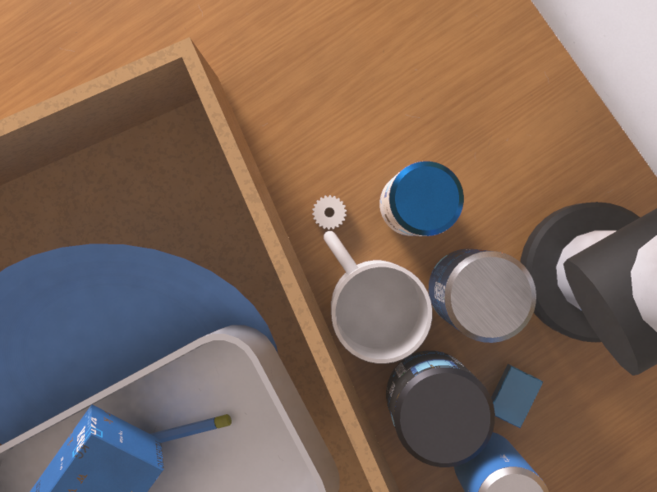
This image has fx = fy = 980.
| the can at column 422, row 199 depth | 27.1 inches. |
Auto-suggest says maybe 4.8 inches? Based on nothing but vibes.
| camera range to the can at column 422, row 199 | 27.1 inches. |
